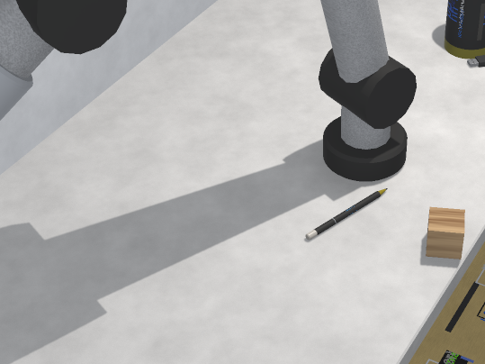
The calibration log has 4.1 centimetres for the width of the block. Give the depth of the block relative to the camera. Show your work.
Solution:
Real span = 4.1 cm (from the question)
Opposite edges: (428, 231), (464, 234)
Span in pixels = √((464 − 428)² + (234 − 231)²) = 36 px
Focal length ≈ 1000 px
Depth = focal length × real span ÷ span in pixels = 1000 × 4.1 ÷ 36 = 113.9 cm
